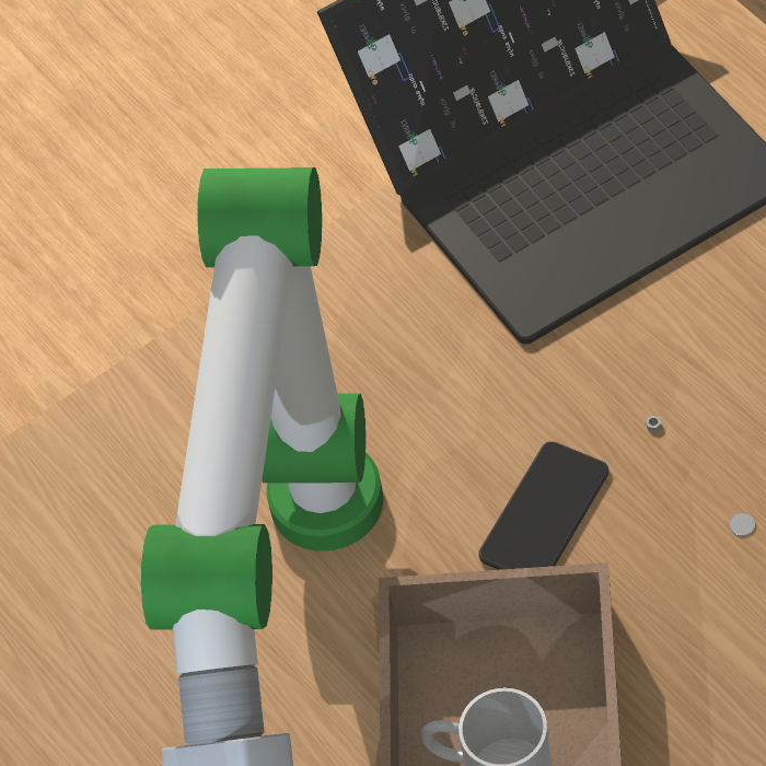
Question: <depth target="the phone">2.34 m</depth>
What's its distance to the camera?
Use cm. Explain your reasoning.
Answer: Depth ≈ 234.0 cm (given)
There's nothing to calculate: the depth is 234.0 cm.
